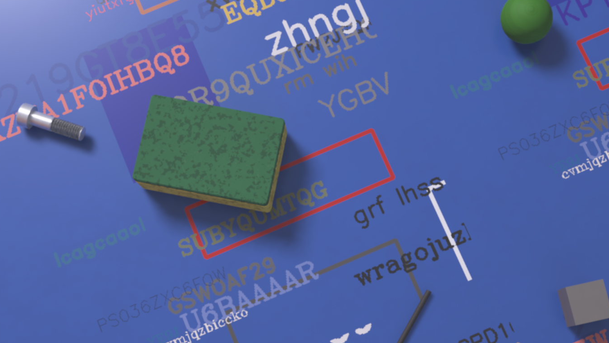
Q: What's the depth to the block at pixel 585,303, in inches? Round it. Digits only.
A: 29
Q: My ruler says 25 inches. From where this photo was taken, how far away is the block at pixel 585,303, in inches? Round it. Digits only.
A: 25
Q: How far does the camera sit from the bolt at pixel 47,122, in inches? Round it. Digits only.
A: 27
